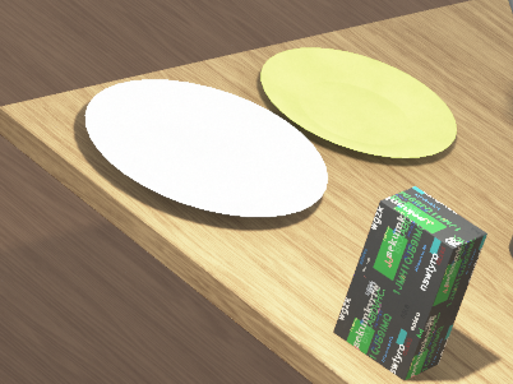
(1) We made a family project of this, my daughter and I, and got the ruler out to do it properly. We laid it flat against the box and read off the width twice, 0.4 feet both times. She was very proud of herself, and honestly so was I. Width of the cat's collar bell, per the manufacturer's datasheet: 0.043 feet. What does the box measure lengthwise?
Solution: approx. 0.6 feet
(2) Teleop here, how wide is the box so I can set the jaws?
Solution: 0.4 feet
